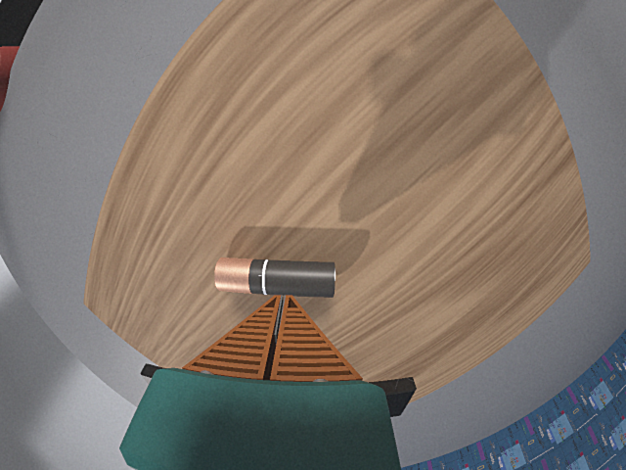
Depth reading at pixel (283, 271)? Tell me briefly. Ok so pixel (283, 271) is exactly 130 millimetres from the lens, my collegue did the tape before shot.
The distance from the camera to pixel (283, 271) is 130 millimetres.

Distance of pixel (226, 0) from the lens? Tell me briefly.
Pixel (226, 0) is at a depth of 81 millimetres.

